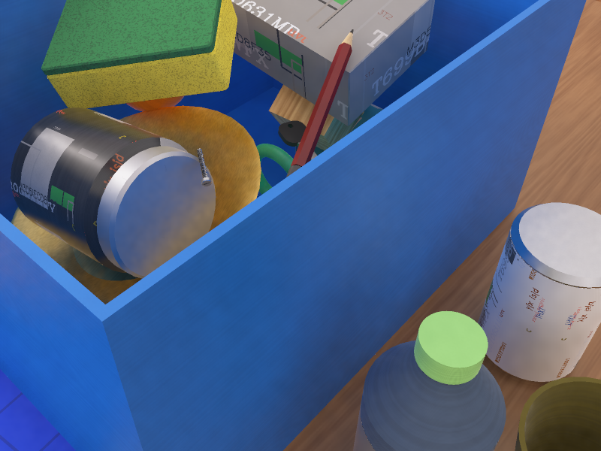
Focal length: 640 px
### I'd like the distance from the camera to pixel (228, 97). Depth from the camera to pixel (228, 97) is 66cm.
The camera is 66cm from pixel (228, 97).

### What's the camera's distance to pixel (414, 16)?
The camera is 44.4cm from pixel (414, 16).

